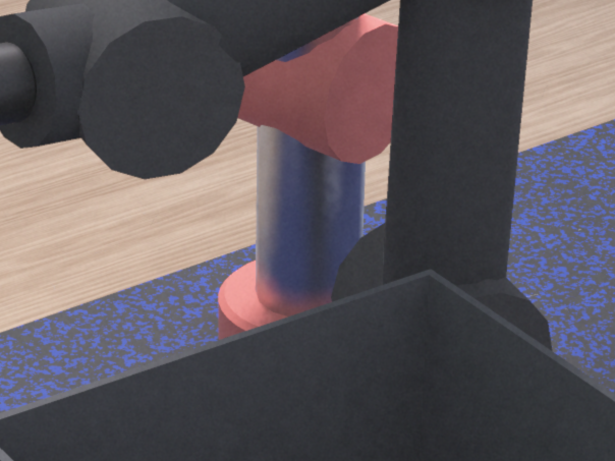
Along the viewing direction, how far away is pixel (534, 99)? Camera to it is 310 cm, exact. It's 310 cm.
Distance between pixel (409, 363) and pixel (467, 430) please It comes to 4.1 cm.
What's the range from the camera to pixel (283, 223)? 129.5 cm.
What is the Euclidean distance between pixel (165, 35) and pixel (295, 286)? I get 32 cm.
